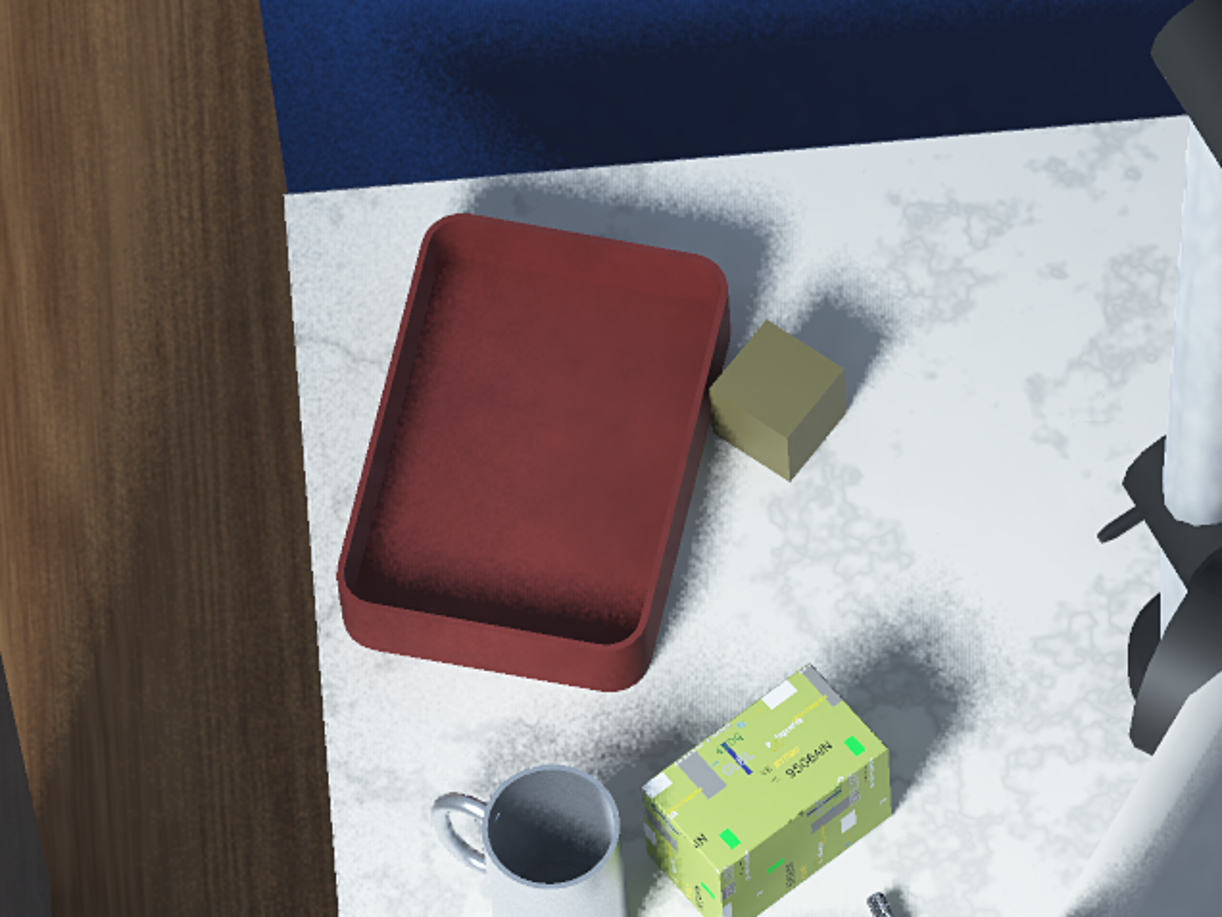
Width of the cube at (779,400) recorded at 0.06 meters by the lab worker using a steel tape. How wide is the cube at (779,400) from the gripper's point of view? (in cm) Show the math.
True size ~ 6.0 cm, as given
Answer: 6.0 cm
